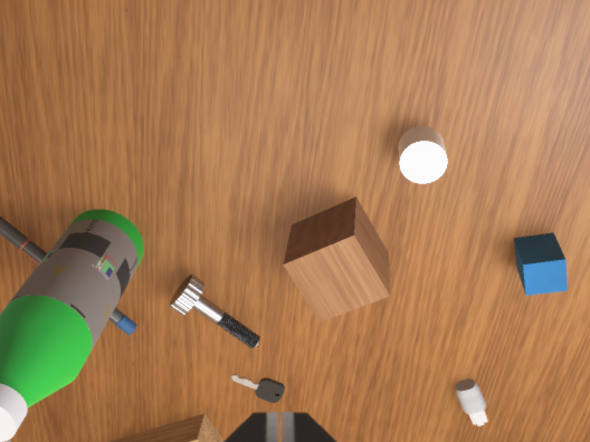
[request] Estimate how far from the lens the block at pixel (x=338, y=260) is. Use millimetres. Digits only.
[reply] 425
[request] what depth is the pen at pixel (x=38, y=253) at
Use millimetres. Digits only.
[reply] 501
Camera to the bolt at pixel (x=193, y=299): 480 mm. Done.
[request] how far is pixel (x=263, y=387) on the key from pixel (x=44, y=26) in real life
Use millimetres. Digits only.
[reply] 318
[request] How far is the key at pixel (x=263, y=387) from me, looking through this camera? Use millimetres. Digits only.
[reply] 546
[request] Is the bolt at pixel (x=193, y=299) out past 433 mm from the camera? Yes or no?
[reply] Yes
